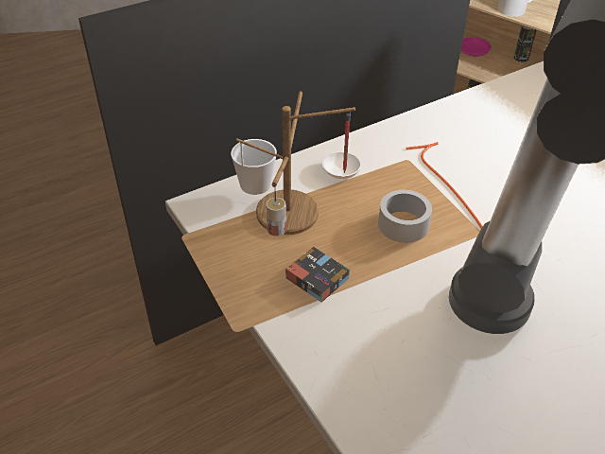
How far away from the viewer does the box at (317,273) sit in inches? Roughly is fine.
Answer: The camera sees the box at (317,273) at a depth of 48 inches.
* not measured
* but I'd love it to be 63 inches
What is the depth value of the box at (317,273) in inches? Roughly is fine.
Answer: Along the camera's viewing axis, the box at (317,273) is 48 inches out.
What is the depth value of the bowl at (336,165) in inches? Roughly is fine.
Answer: The bowl at (336,165) has a depth from the camera of 58 inches.
